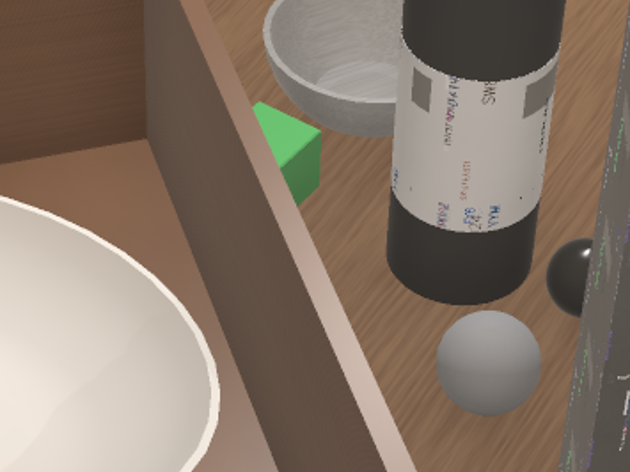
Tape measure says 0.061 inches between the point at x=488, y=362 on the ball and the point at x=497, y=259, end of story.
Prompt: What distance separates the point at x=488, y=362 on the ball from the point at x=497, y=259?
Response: I think there's been a mix-up: it looks like 2.7 inches, not 0.061 inches.

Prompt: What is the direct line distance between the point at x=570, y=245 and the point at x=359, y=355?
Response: 7.7 inches.

